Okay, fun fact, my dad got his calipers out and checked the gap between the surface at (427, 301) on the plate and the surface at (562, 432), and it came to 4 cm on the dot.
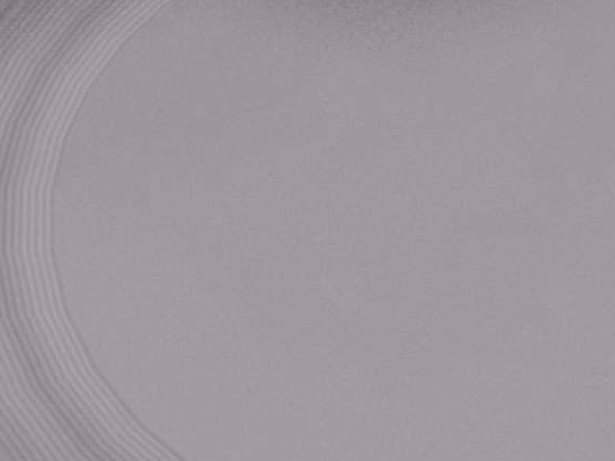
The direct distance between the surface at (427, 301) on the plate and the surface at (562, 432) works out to 4 cm.
